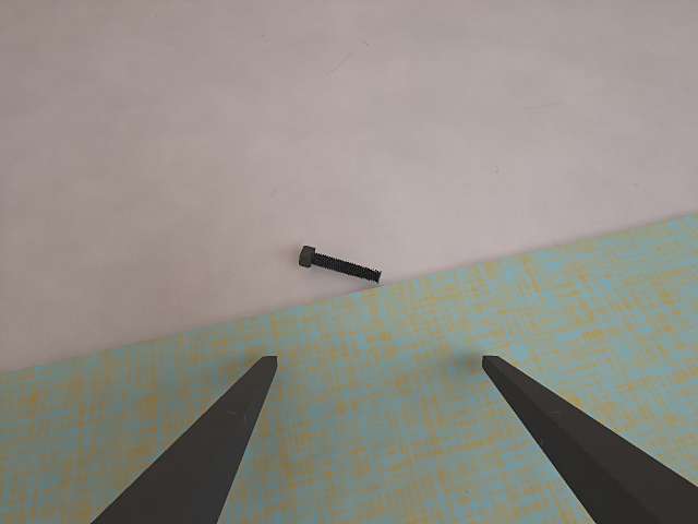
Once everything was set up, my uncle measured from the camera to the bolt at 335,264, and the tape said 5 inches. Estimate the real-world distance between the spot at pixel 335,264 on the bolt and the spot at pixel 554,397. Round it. ~3 inches.
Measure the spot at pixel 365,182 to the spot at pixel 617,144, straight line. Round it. ~5 inches.
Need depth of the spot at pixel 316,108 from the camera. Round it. ~7 inches.
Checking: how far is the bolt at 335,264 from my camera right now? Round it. 5 inches.
